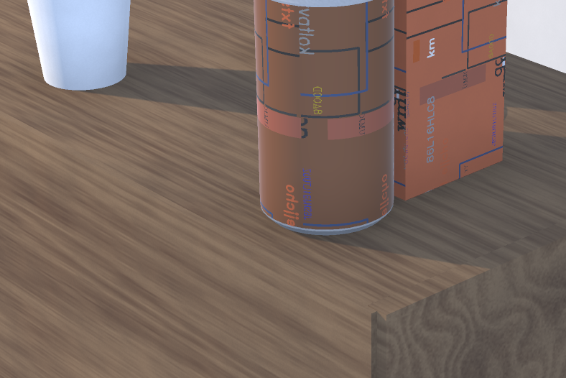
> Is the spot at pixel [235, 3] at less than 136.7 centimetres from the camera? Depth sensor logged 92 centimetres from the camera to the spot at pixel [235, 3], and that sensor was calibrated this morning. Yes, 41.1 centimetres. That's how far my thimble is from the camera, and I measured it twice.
Yes.
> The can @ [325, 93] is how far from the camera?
65.5 centimetres.
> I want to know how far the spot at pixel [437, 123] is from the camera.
70.5 centimetres.
